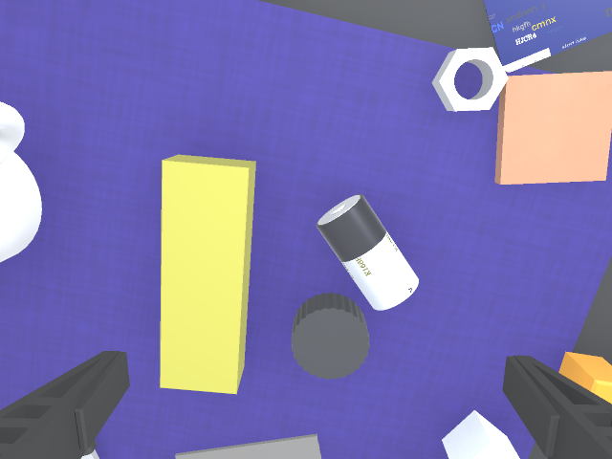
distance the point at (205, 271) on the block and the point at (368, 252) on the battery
~7.4 centimetres

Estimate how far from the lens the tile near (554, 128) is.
~21.5 centimetres

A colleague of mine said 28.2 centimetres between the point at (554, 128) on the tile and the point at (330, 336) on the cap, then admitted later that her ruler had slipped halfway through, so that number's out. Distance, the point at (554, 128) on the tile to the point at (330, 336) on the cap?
~14.1 centimetres

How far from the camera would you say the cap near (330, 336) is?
~22.9 centimetres

